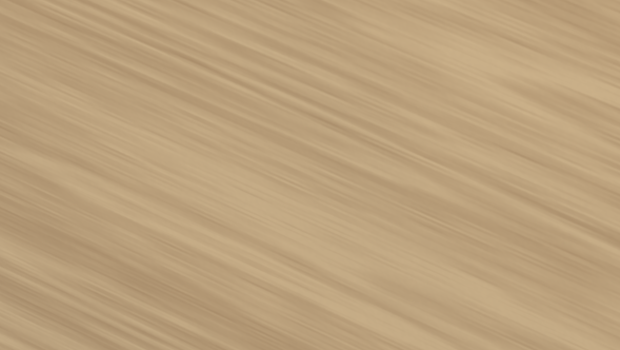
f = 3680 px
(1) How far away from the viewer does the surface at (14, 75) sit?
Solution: 55.5 centimeters.
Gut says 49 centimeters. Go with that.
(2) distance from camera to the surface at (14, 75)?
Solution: 55.5 centimeters.
